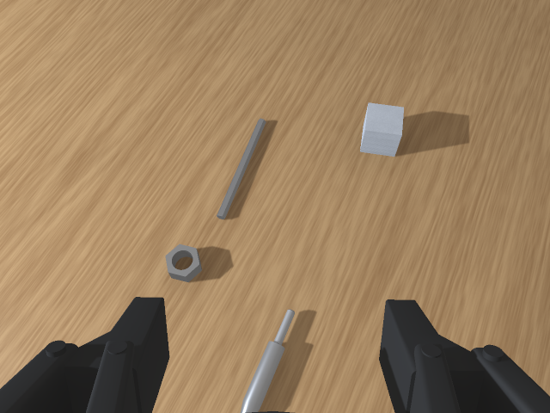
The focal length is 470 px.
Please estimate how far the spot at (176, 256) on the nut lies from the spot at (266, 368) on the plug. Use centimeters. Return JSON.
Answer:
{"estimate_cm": 7.4}
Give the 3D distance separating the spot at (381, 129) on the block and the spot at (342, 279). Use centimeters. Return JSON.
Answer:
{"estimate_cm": 8.6}
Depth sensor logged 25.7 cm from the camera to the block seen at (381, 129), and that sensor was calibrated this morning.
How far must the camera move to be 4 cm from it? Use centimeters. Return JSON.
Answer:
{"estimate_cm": 21.7}
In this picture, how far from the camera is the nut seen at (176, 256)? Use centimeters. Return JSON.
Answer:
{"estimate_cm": 24}
